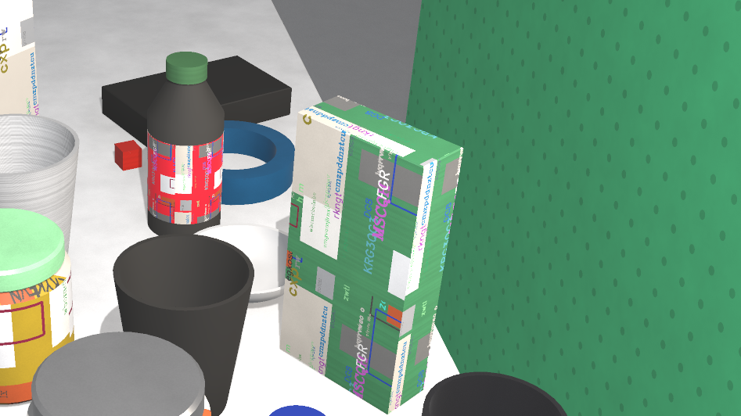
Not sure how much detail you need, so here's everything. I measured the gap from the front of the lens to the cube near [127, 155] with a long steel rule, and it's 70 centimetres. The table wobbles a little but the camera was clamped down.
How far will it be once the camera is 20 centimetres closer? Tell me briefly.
Going by the figure you gave, it's 50 centimetres.
